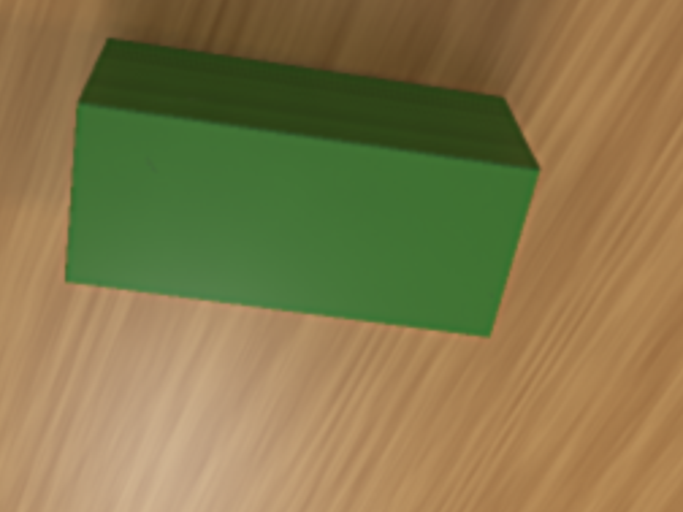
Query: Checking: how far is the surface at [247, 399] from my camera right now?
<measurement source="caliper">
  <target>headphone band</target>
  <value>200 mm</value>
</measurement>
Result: 249 mm
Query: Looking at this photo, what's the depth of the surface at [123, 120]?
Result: 174 mm
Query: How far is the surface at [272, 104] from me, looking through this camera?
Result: 187 mm
